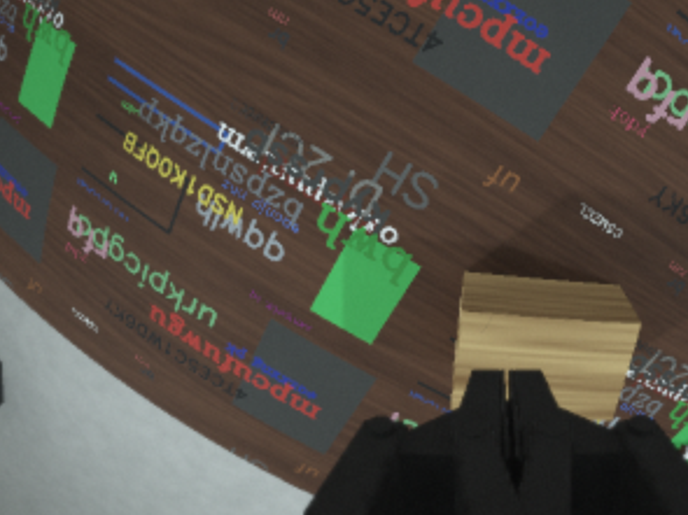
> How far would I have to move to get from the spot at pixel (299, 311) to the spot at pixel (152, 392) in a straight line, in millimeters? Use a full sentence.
The direct distance between the spot at pixel (299, 311) and the spot at pixel (152, 392) works out to 111 millimeters.
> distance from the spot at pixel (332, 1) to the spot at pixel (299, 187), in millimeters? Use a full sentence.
The spot at pixel (332, 1) and the spot at pixel (299, 187) are 69 millimeters apart.
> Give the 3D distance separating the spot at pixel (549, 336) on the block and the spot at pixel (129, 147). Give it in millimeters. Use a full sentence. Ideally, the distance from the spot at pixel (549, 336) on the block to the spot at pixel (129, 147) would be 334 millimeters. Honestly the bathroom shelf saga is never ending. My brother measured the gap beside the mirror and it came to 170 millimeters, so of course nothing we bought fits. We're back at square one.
The distance from the spot at pixel (549, 336) on the block to the spot at pixel (129, 147) is 182 millimeters.
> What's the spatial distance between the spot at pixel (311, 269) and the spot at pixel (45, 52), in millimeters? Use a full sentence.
Taking depth into account, the spot at pixel (311, 269) and the spot at pixel (45, 52) are 162 millimeters apart.
